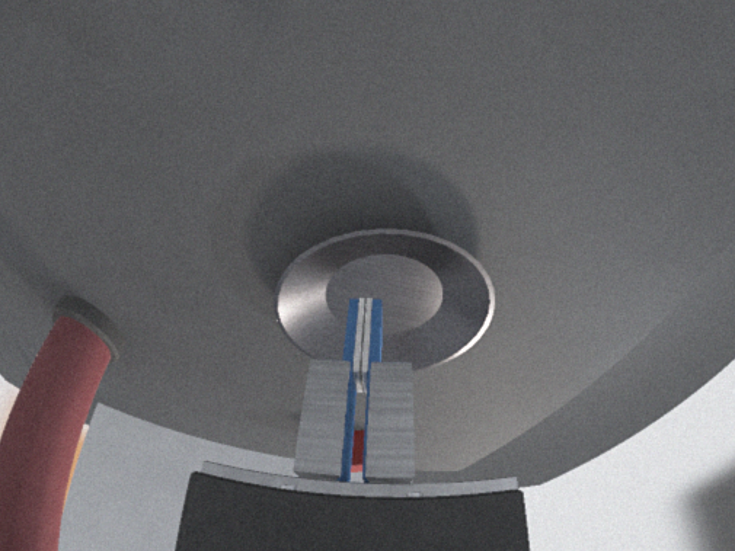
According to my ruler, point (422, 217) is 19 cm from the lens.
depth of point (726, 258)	122 cm
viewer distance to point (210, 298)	24 cm
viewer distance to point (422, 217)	19 cm
